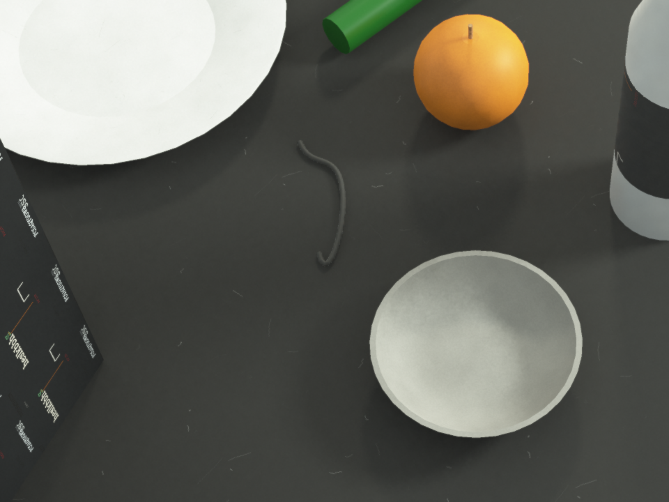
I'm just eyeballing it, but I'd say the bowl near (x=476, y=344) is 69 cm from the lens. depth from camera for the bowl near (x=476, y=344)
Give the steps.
Physical size: about 10.8 cm
Edges: (370, 337), (581, 350)
Size in the image = sqrt((581 - 370)^2 + (350 - 337)^2) = 211 px
Focal length: about 1490 px
Depth = focal length * physical size / size in the image = 1490 * 10.8 / 211 = 76.3 cm
